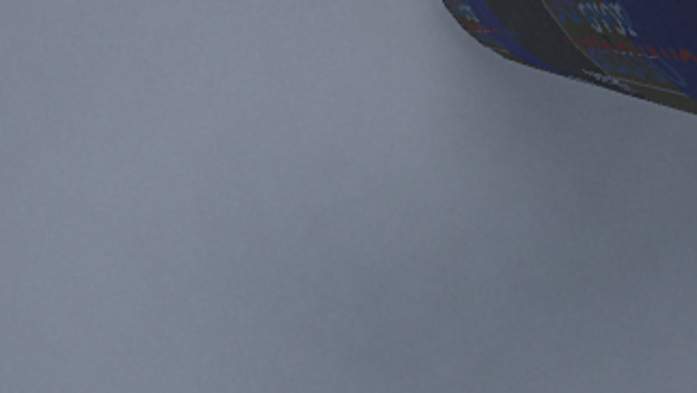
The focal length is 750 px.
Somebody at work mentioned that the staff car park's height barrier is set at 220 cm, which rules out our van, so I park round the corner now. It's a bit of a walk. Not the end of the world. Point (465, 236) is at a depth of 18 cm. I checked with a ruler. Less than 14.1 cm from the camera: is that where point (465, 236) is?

No.

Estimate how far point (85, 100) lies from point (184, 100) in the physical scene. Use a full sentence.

Point (184, 100) and point (85, 100) are 2.2 cm apart.

